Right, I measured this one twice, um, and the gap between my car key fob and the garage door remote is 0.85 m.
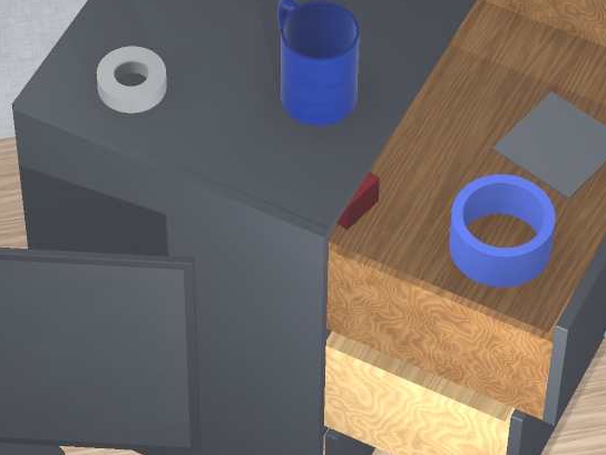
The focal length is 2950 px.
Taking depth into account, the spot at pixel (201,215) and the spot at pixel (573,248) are 0.37 m apart.
